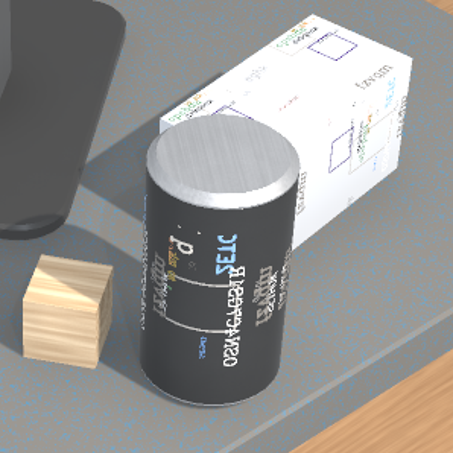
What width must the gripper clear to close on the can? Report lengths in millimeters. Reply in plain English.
Close to 65 mm.

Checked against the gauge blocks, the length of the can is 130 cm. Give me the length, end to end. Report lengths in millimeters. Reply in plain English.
130 cm can't be right. It looks like about 133 mm.

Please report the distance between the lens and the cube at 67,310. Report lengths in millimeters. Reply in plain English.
Roughly 899 mm.

